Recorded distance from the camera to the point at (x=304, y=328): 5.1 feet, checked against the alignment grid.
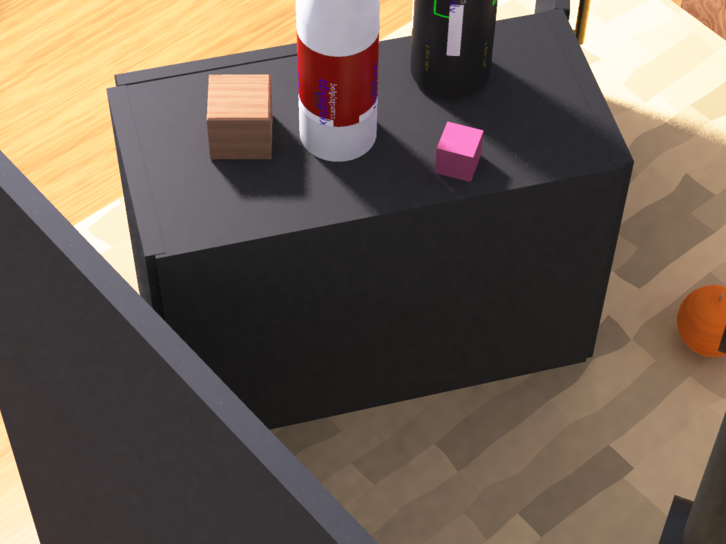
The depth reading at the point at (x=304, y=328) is 5.1 feet.
